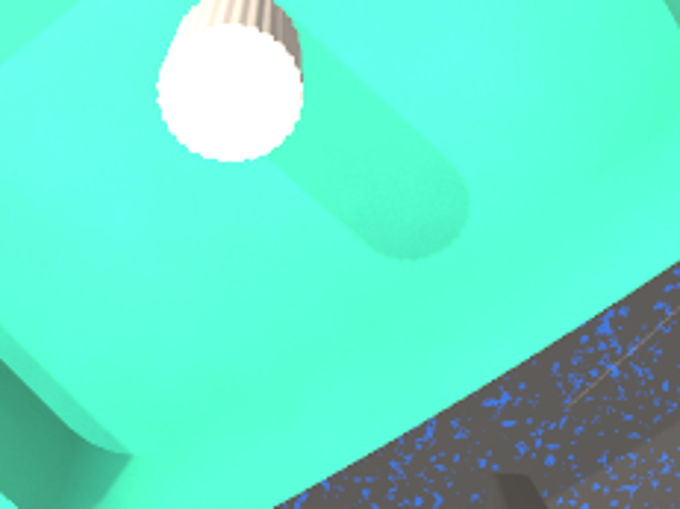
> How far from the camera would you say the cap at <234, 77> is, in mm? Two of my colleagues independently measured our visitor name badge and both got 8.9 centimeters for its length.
151 mm.
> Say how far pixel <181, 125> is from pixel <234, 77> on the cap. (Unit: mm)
12 mm.
